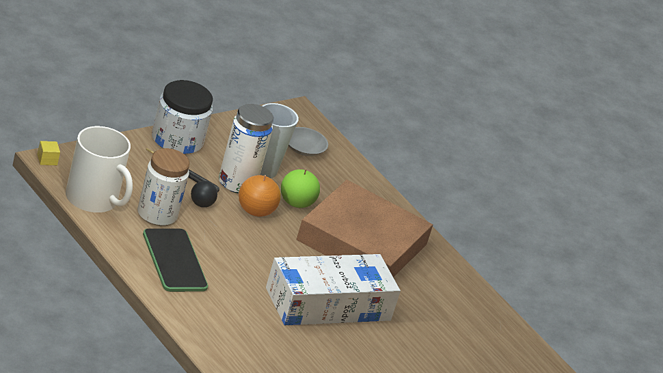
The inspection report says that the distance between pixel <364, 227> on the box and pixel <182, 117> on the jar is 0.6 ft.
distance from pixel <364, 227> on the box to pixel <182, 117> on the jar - 0.6 ft.
